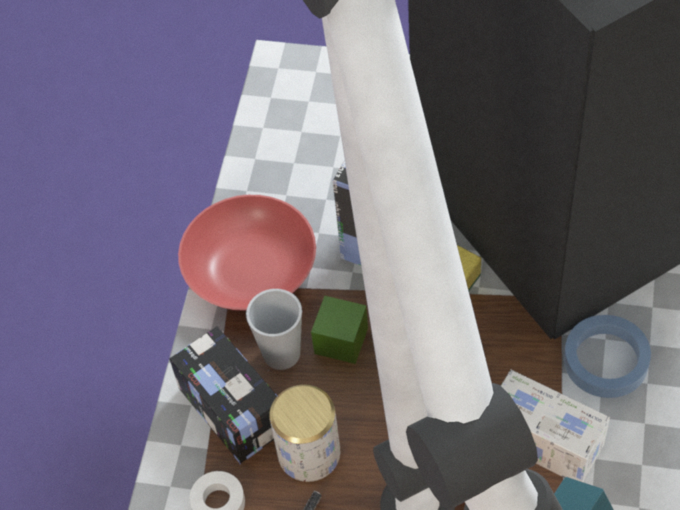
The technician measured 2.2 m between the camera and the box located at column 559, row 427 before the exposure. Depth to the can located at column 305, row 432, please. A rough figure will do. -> 2.2 m.
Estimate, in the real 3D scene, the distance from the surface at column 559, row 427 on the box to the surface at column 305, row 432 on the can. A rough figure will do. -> 0.4 m.
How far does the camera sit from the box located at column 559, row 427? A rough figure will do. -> 2.2 m.
